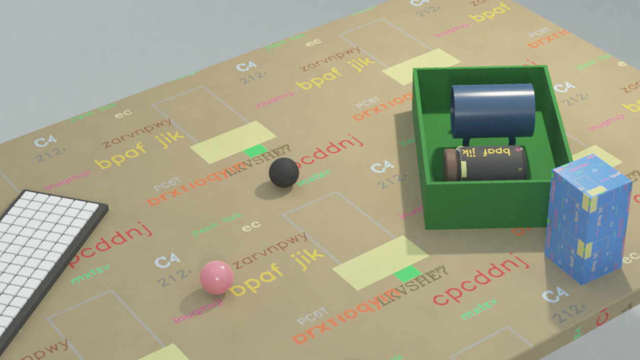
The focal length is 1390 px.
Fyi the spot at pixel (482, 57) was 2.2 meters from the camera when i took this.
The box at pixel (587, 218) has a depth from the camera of 1.7 meters.
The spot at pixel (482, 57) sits 2.2 meters from the camera.
